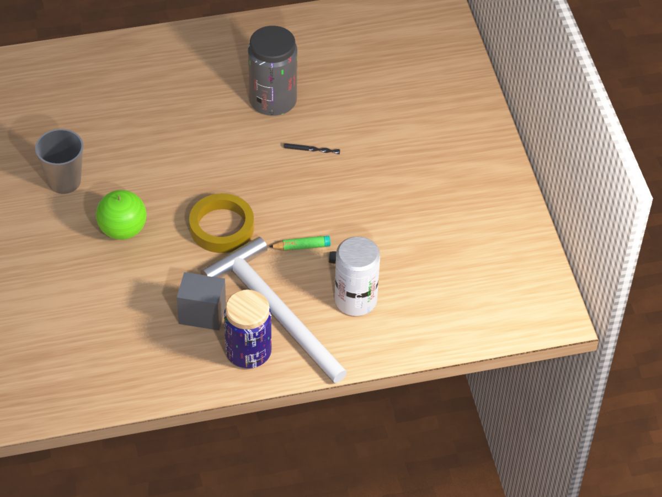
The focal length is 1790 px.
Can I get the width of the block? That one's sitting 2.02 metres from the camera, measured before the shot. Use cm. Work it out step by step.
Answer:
Distance ≈ 202.0 cm (from the question)
Edges: (176, 297), (225, 304)
Size in the image = √((225 − 176)² + (304 − 297)²) = 49 px
Real size = distance × size in the image / focal length = 202.0 × 49 / 1790 = 5.5 cm
